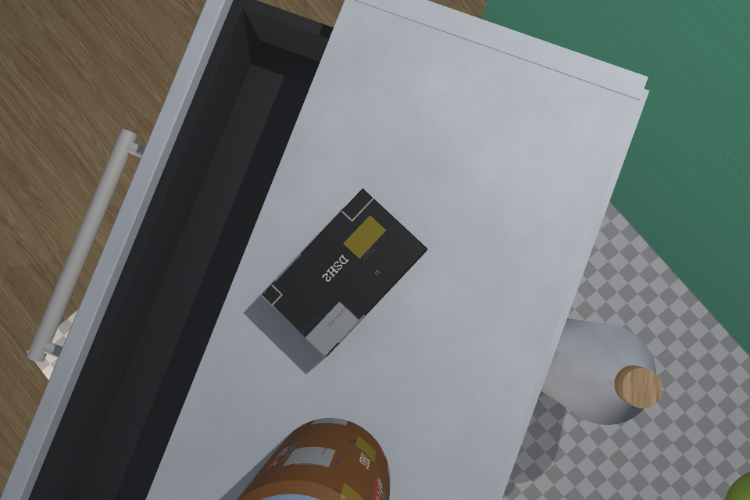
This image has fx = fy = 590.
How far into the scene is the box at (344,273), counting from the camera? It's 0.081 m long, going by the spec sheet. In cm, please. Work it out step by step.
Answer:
Actual size = 8.1 cm (your figure)
Opposite edges: (294, 326), (394, 219)
Size in the image = √((394 − 294)² + (326 − 219)²) = 146 px
Distance from the camera = focal length × actual size ÷ size in the image = 590 × 8.1 ÷ 146 = 32.7 cm
